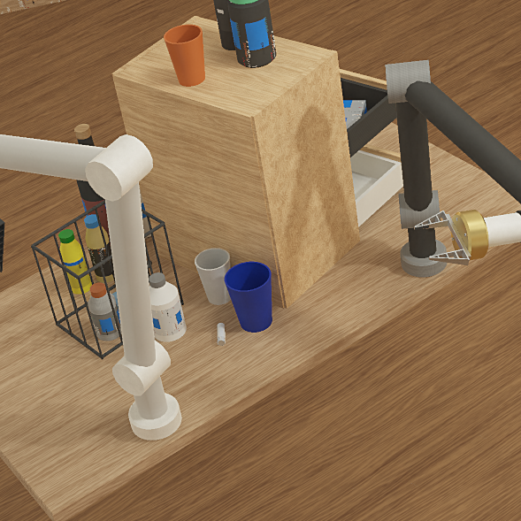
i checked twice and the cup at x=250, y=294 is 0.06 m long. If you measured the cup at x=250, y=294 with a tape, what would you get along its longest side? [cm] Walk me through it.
True size: about 6.0 cm (from the question)
No estimate is needed, so the answer is 6.0 cm.
